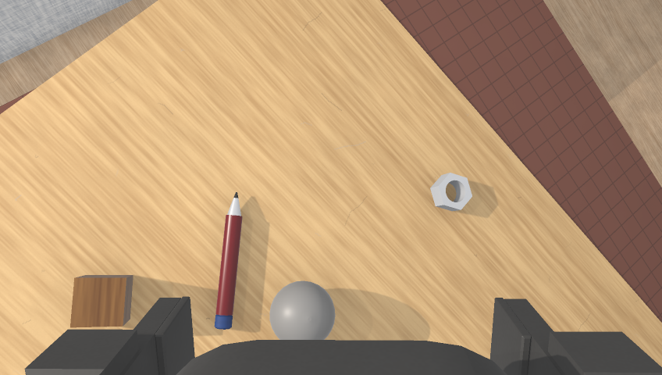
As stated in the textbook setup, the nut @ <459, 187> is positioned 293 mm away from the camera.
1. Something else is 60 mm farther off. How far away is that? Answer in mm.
353 mm
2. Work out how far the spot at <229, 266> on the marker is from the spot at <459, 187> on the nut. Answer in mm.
149 mm
